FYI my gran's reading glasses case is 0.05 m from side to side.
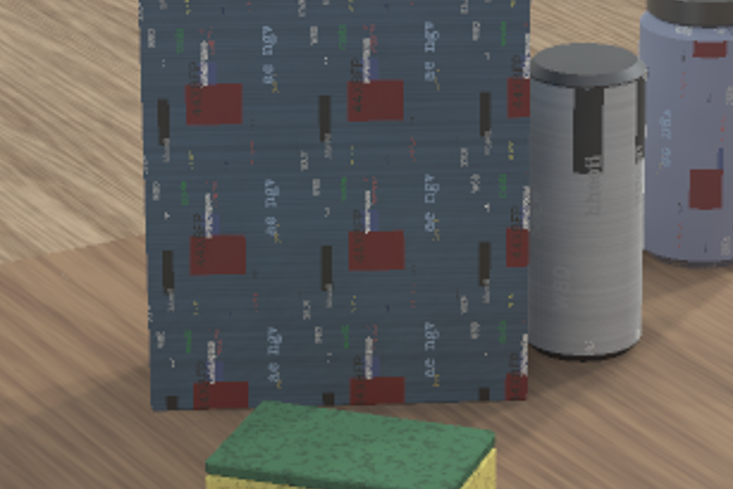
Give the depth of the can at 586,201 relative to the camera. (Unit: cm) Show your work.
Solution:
Actual size ≈ 14.0 cm
Endpoints: (583, 361), (589, 44)
Size in the image = √((589 − 583)² + (361 − 44)²) = 317 px
Focal length ≈ 3750 px
Distance = focal length × actual size / size in the image = 3750 × 14.0 / 317 = 165.6 cm
